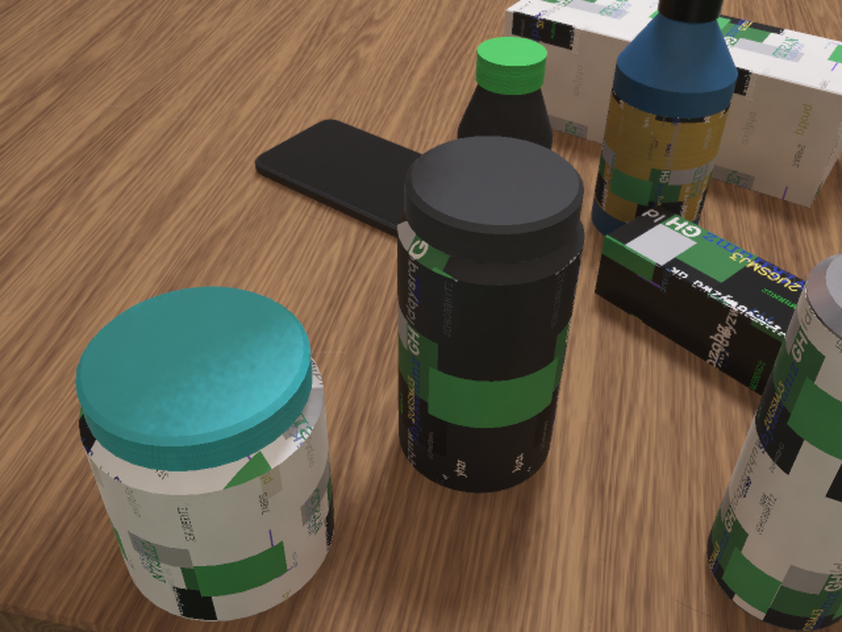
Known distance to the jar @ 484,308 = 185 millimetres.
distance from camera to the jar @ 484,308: 185 millimetres
